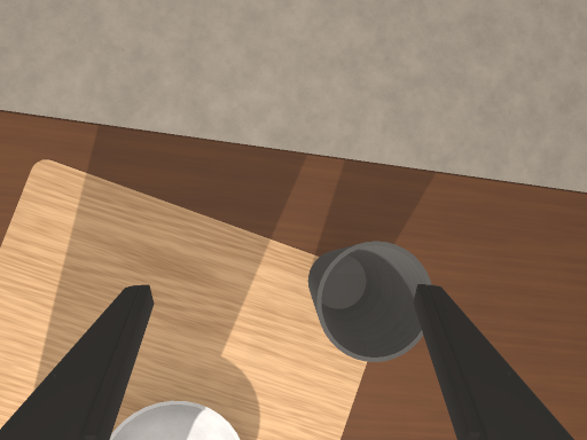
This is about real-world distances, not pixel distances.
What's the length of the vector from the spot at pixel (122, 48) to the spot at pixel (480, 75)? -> Roughly 0.955 m
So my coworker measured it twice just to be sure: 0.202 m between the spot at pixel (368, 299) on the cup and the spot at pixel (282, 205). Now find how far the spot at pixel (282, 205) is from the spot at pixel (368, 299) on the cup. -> 0.202 m
